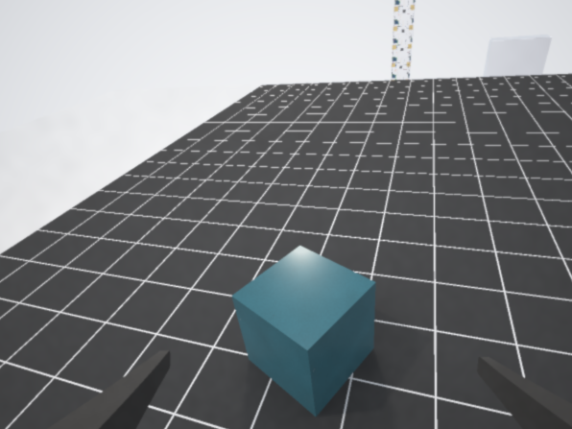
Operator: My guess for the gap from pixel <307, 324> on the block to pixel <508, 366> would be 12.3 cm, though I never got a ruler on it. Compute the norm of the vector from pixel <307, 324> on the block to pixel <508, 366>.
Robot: 10.3 cm
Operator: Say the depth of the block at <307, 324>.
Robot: 14.2 cm
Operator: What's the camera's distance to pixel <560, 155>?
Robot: 33.7 cm
